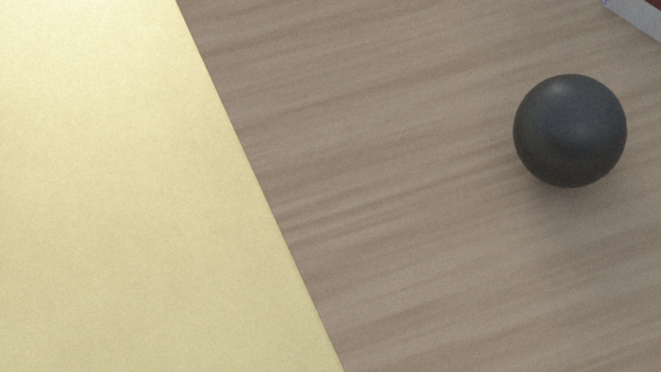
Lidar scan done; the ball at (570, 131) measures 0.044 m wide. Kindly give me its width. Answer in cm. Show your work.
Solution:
Actual size ~ 4.4 cm (your figure)
No estimate is needed, so the answer is 4.4 cm.
